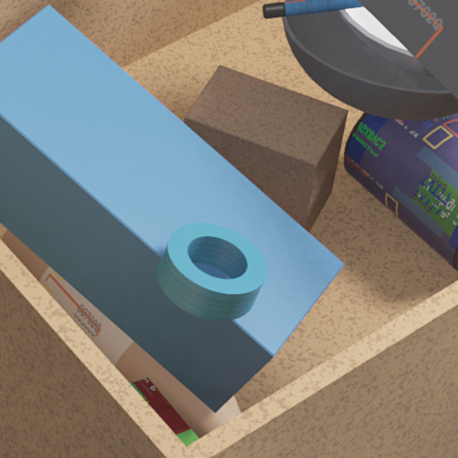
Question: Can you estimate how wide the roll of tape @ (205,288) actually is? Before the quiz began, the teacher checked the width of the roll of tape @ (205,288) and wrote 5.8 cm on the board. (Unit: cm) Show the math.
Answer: Real size = 5.8 cm (your figure)
So the width is 5.8 cm.
